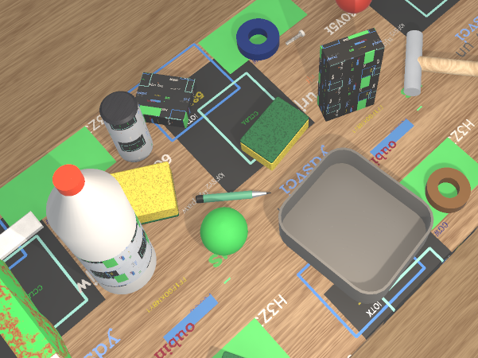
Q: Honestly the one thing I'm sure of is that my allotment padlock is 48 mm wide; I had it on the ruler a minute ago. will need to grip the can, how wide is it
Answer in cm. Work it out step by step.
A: Distance ≈ 105.1 cm
Opposite edges: (110, 134), (143, 118)
Size in the image = sqrt((143 - 110)^2 + (134 - 118)^2) = 37 px
Focal length ≈ 750 px
Physical size = distance * size in the image / focal length = 105.1 * 37 / 750 = 5.2 cm
